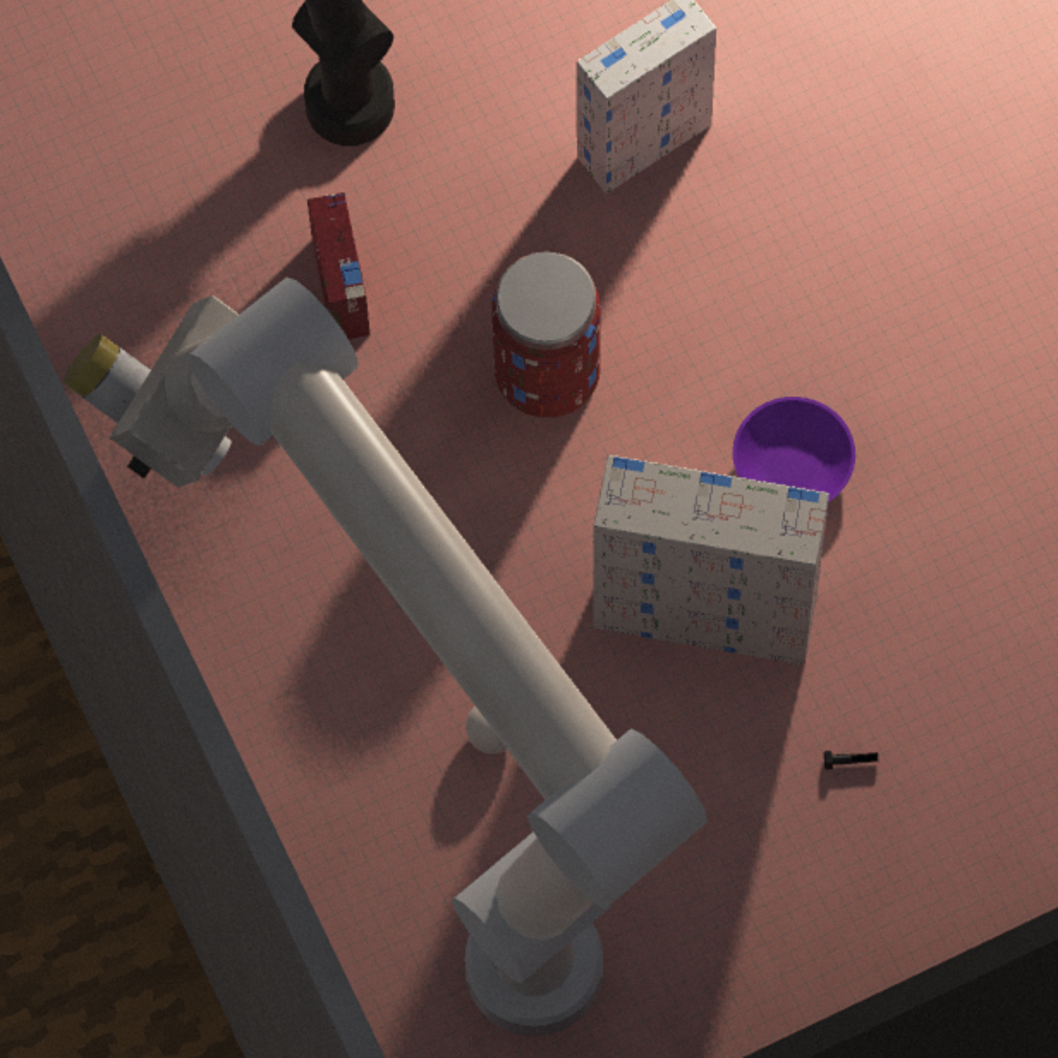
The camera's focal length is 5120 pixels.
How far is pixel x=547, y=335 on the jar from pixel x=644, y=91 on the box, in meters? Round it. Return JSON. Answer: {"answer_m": 0.2}
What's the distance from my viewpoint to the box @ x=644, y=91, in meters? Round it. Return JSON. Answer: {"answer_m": 3.8}
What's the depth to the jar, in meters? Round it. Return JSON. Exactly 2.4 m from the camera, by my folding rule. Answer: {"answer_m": 2.4}
